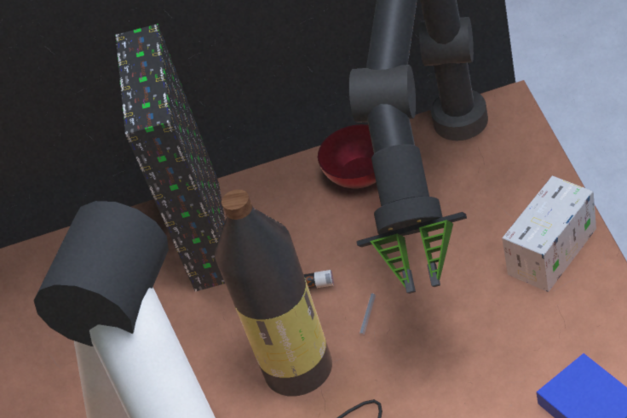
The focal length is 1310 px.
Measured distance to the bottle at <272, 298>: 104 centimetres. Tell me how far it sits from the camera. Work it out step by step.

Depth = 104.0 cm, as given
No estimate is needed, so the answer is 104.0 cm.
